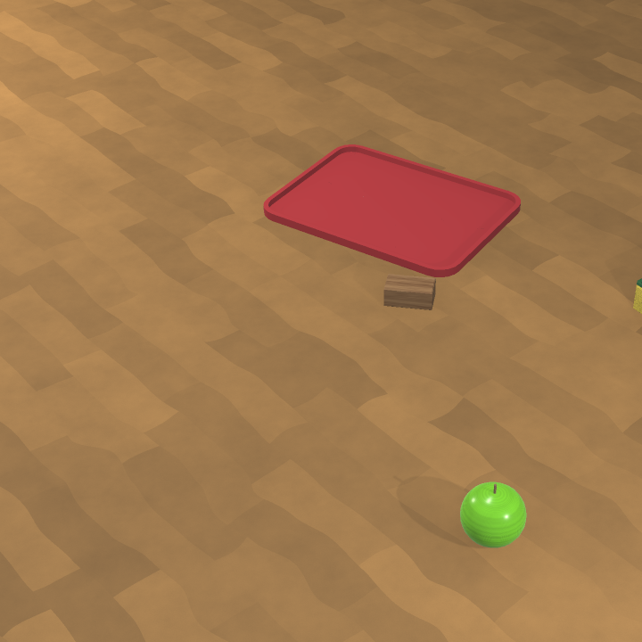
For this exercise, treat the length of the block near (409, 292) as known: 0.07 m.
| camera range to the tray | 1.92 m |
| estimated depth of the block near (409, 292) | 1.7 m |
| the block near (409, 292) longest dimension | 0.07 m |
